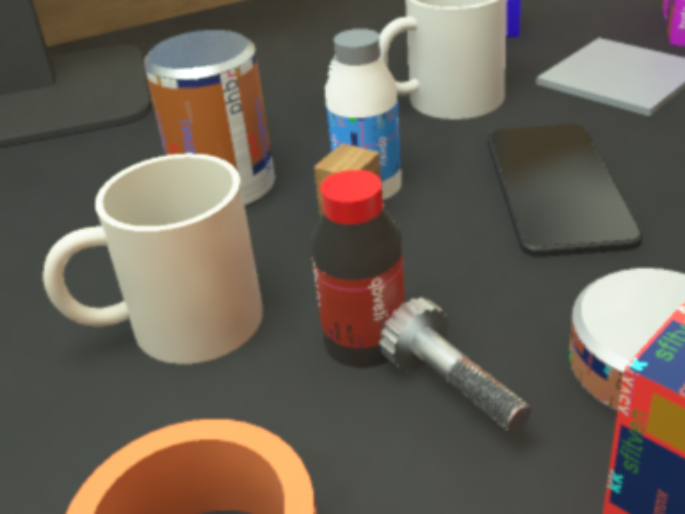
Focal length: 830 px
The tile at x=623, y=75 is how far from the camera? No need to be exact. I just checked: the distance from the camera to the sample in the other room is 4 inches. 27 inches
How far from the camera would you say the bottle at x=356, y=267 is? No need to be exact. 16 inches
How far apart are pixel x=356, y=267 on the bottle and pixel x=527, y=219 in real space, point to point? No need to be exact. 7 inches
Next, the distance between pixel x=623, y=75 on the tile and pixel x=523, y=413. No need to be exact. 16 inches
